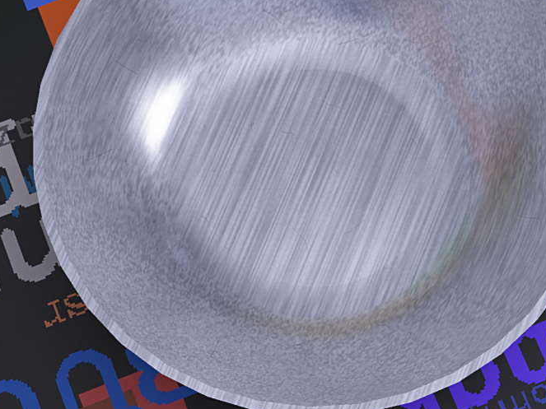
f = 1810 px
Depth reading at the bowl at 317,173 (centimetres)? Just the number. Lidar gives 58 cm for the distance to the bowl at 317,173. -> 58
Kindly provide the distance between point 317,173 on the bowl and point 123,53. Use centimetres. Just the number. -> 7.3
